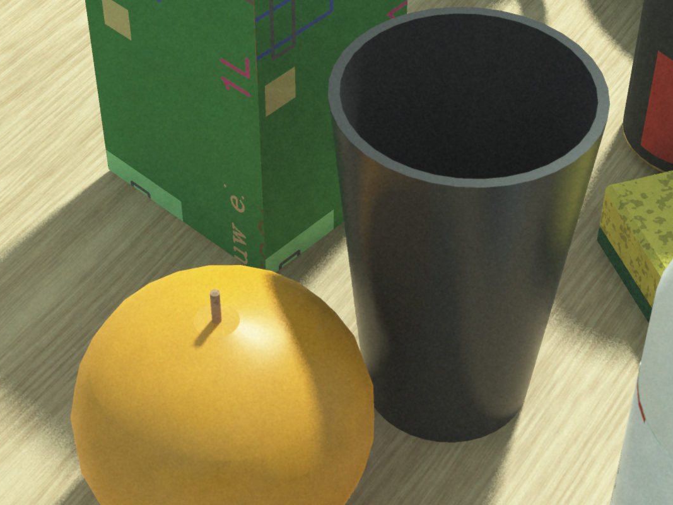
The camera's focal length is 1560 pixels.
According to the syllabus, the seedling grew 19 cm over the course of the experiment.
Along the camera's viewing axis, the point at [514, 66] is 42.8 cm out.
